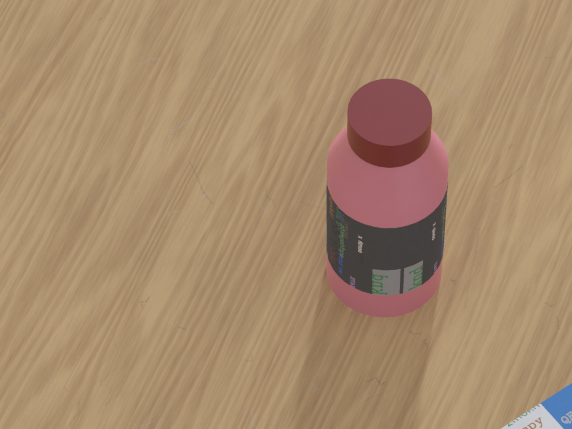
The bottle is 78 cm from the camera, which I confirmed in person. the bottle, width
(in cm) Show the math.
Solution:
Depth = 78.0 cm (as stated)
Opposite edges: (327, 197), (446, 198)
Span in pixels = √((446 - 327)² + (198 - 197)²) = 119 px
Focal length ≈ 2900 px
Actual span = depth × span in pixels / focal length = 78.0 × 119 / 2900 = 3.2 cm
